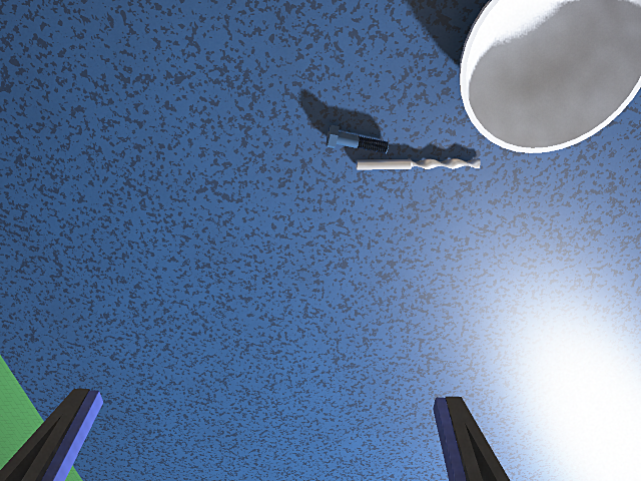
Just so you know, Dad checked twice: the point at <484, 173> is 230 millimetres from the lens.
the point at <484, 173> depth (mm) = 230
